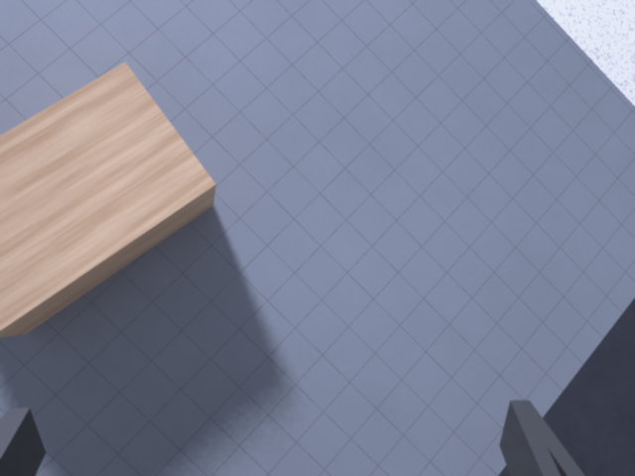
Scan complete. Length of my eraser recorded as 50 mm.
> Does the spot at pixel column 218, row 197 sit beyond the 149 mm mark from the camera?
yes
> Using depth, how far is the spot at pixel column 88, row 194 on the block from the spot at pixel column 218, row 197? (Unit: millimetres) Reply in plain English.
A straight line from the spot at pixel column 88, row 194 on the block to the spot at pixel column 218, row 197 would be 47 mm long.
